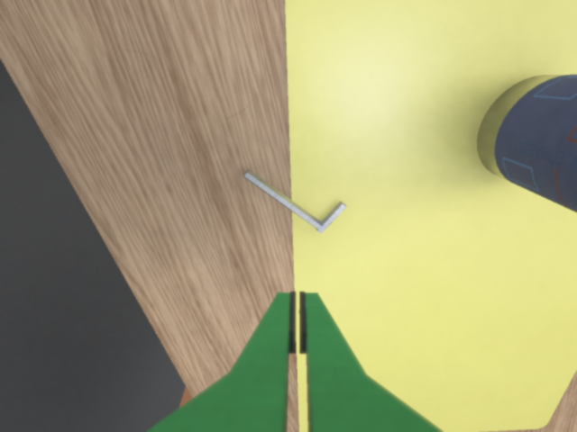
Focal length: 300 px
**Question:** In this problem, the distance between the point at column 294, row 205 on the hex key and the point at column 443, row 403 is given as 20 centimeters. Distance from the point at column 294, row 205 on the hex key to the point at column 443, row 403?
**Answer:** 20 centimeters

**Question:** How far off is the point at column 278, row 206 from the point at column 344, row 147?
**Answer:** 4.4 centimeters

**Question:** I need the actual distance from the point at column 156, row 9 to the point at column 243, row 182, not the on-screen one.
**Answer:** 7.8 centimeters

